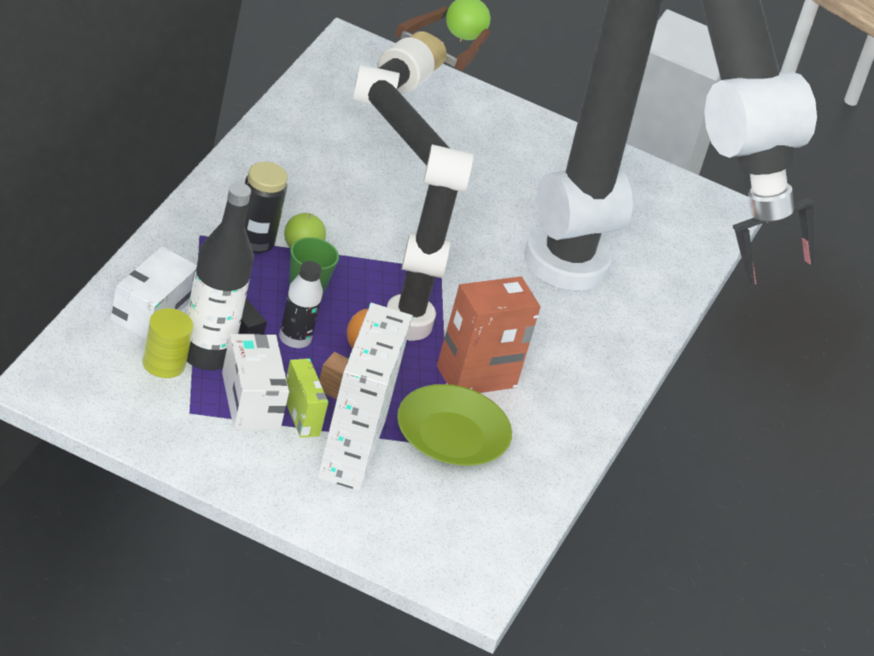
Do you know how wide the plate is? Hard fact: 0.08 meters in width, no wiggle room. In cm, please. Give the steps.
Actual span = 8.0 cm (as stated)
No estimate is needed, so the answer is 8.0 cm.
